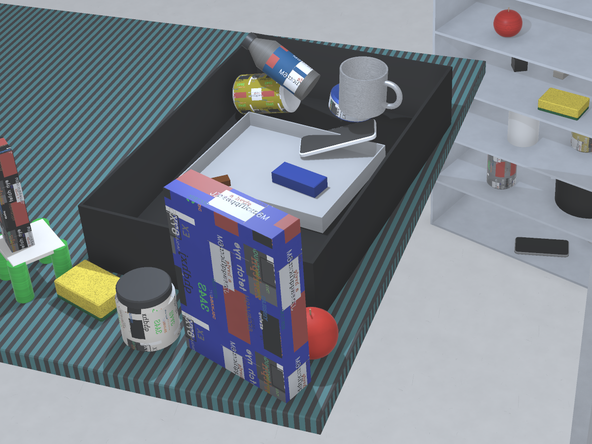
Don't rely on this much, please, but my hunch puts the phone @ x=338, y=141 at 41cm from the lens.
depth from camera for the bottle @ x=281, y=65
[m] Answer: The bottle @ x=281, y=65 sits 2.08 m from the camera.
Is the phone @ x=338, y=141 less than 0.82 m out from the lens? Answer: nope
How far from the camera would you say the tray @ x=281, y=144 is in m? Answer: The camera sees the tray @ x=281, y=144 at a depth of 2.14 m.
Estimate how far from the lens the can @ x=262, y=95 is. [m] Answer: The distance from the camera to the can @ x=262, y=95 is 2.15 m.
